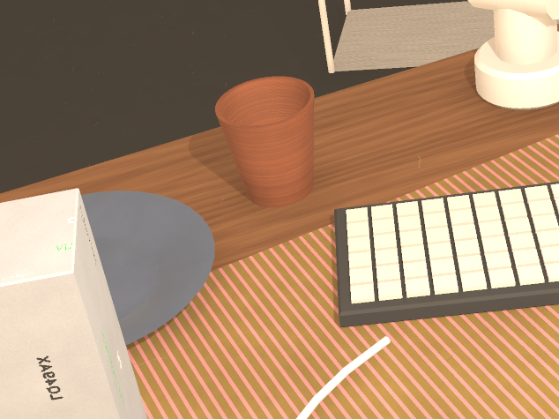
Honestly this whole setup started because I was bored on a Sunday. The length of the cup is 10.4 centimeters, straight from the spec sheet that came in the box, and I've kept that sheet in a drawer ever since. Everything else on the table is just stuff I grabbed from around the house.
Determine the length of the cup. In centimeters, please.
From what you told me, 10.4 centimeters.
